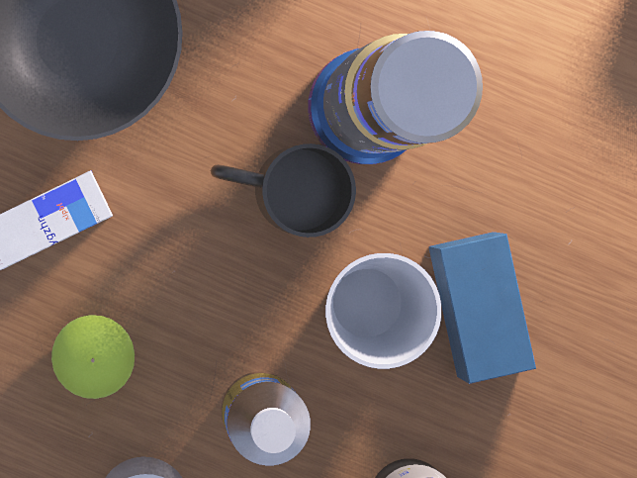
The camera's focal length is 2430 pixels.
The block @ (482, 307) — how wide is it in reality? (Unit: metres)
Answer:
0.06m
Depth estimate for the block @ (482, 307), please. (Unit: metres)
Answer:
1.75m
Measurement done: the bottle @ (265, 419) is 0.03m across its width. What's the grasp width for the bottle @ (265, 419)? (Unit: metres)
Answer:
0.03m
